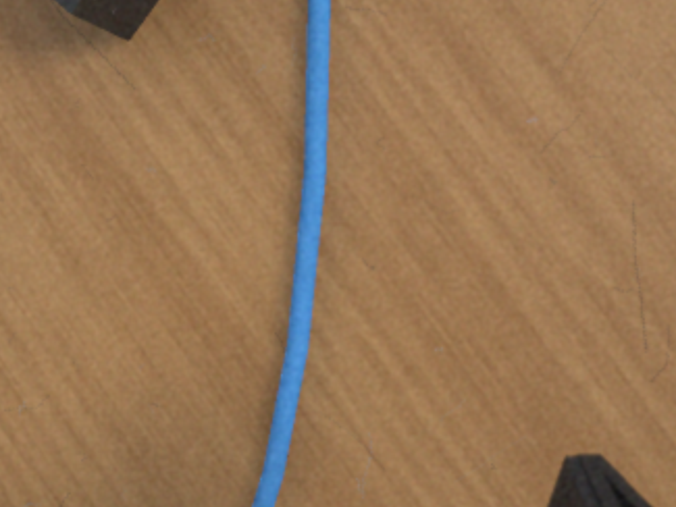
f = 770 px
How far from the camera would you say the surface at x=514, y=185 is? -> That's 17.7 cm.
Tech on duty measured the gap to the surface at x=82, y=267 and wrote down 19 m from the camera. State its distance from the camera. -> It looks closer to 19 cm, so I'd double-check that 19 m.
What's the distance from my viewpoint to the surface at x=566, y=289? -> Its depth is about 17.8 cm.
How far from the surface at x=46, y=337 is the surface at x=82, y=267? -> It comes to 2.1 cm.
